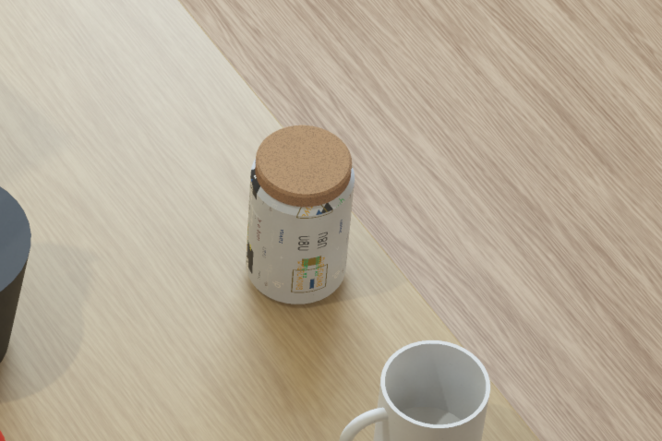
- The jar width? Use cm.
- Approx. 8 cm
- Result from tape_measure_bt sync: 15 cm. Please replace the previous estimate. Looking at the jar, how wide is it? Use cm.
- 15 cm
